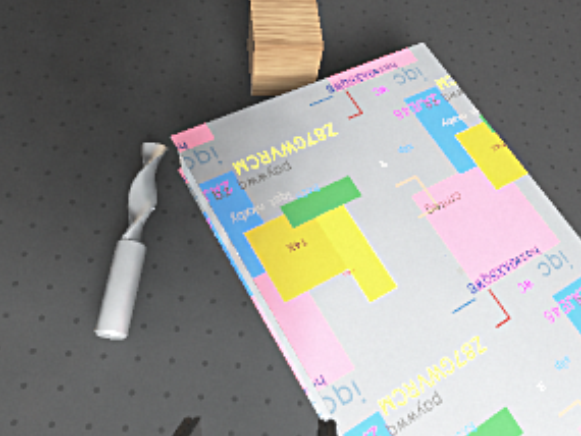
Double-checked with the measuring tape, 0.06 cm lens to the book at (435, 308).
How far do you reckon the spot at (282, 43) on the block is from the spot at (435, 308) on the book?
14.6 cm
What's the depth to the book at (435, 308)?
About 17.8 cm, going by the photo. Is 0.06 cm a typo?
